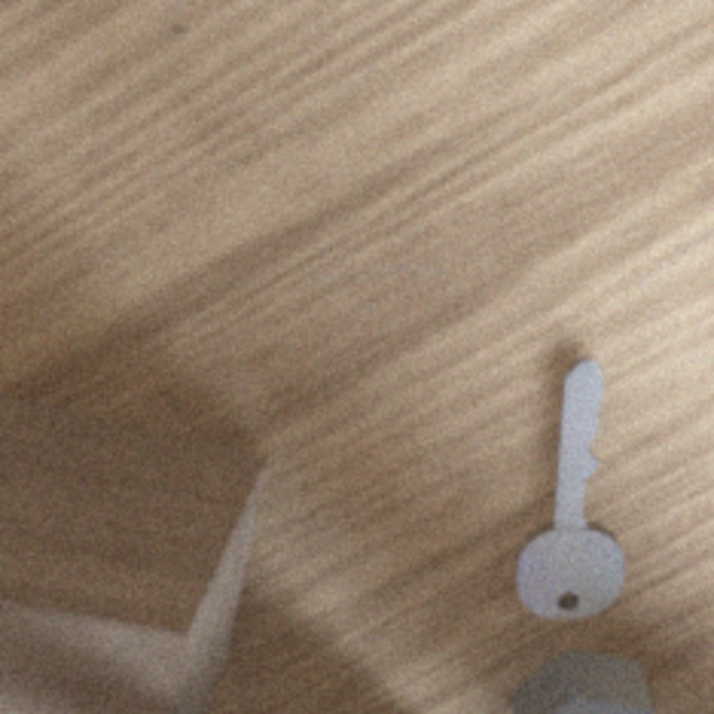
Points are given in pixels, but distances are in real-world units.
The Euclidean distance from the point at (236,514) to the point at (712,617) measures 0.089m.
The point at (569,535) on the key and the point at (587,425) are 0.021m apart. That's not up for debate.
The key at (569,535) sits 0.142m from the camera.
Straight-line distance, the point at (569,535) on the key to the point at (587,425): 0.021m.
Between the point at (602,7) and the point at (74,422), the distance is 0.1m.
